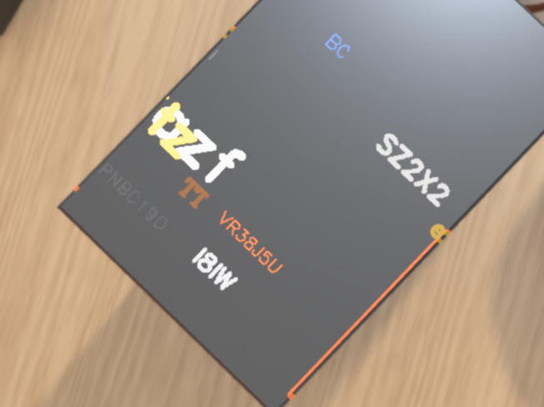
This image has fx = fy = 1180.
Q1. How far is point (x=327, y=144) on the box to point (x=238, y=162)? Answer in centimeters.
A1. 1.9 centimetres

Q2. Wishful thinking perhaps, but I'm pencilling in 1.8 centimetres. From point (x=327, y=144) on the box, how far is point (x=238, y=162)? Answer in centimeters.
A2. 1.9 centimetres

